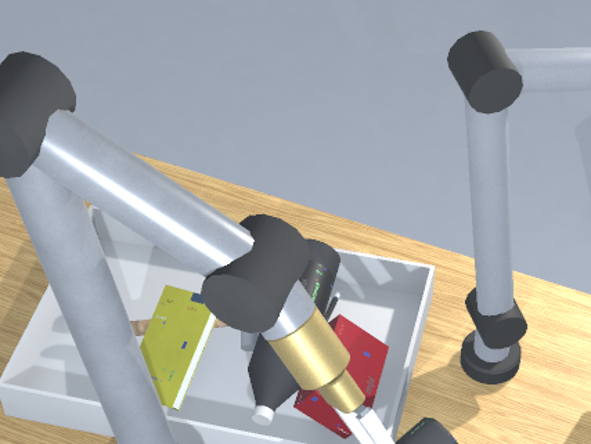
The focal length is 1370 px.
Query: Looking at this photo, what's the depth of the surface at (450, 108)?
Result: 12.8 feet
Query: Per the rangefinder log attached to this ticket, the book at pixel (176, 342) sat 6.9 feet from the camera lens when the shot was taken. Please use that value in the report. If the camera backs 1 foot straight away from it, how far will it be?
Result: 7.9 feet
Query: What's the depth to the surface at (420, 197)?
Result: 12 feet
